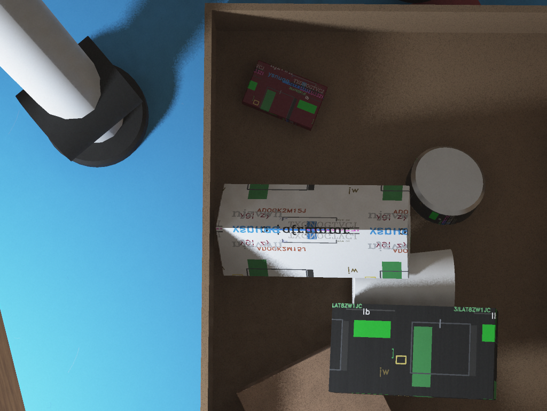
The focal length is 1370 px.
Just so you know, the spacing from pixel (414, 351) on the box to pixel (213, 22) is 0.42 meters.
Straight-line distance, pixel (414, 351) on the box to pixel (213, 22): 0.42 meters.
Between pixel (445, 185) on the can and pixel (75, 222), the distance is 0.42 meters.
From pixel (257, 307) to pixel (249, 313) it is 0.01 meters.
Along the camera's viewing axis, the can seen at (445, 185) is 1.51 meters out.
